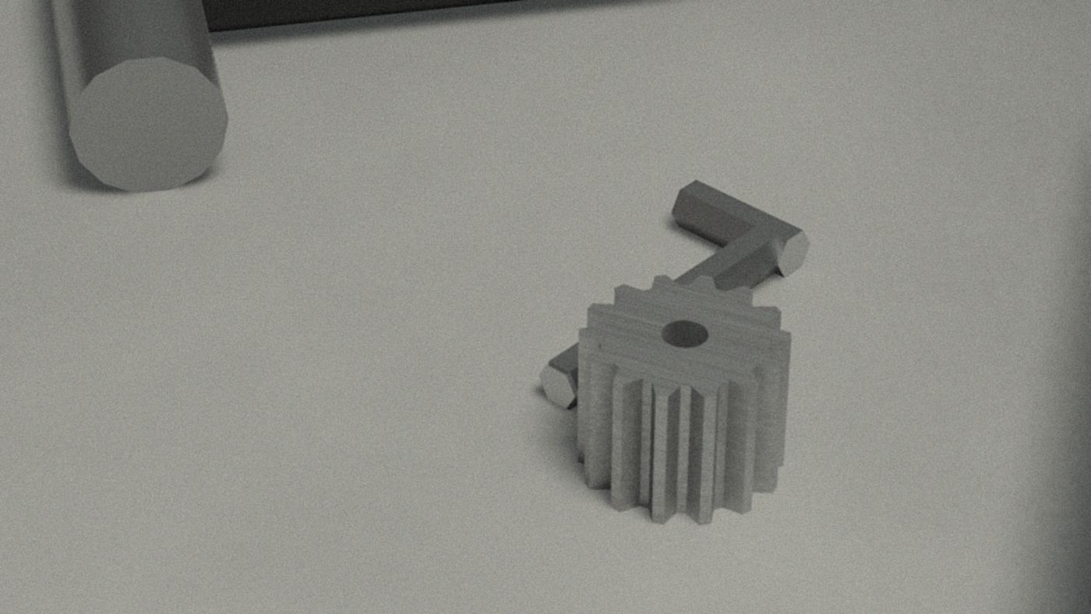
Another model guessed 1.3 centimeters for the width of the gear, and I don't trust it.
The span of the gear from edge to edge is 3 centimeters.
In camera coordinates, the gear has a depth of 39.6 centimeters.
